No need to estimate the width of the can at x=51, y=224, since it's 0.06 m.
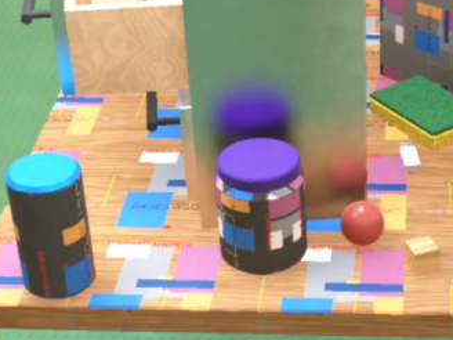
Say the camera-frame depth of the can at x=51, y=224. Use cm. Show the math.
Physical span ≈ 6.0 cm (given)
Edges: (13, 232), (87, 219)
Span in the image = √((87 - 13)² + (232 - 219)²) = 75 px
Focal length ≈ 1370 px
Depth = focal length · physical span / span in the image = 1370 · 6.0 / 75 = 109.6 cm
